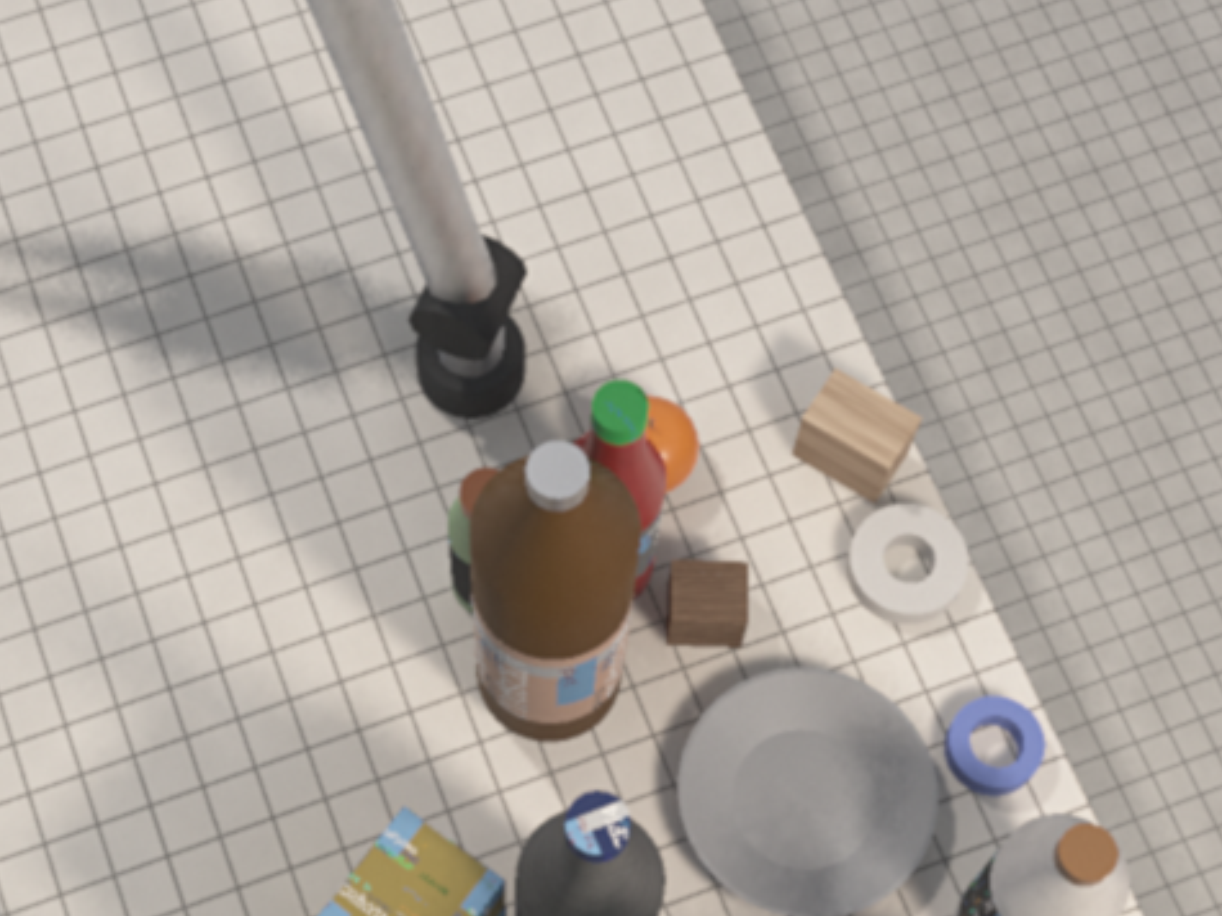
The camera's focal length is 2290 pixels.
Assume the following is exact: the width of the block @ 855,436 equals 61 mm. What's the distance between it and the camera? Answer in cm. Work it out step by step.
Physical size = 6.1 cm, as given
Edge pixels: (808, 408), (901, 462)
Size in the image = √((901 − 808)² + (462 − 408)²) = 108 px
Depth = focal length × physical size ÷ size in the image = 2290 × 6.1 ÷ 108 = 129.3 cm
